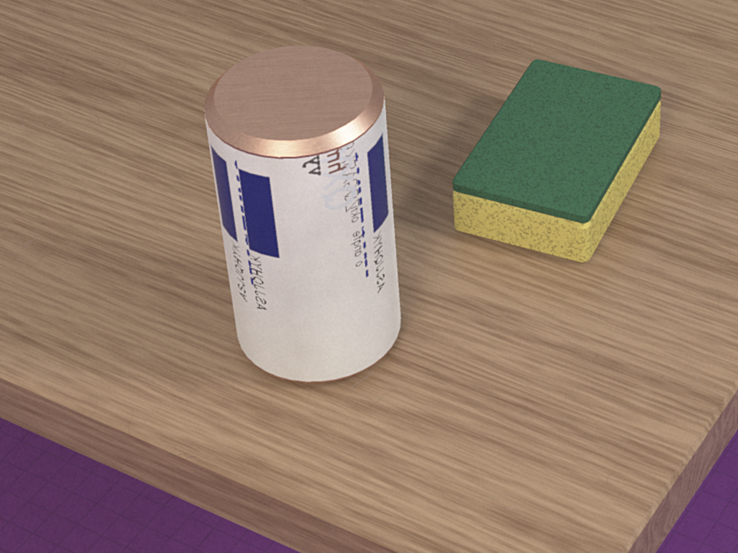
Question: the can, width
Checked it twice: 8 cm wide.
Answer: 8 cm

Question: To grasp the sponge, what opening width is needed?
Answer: 8 cm

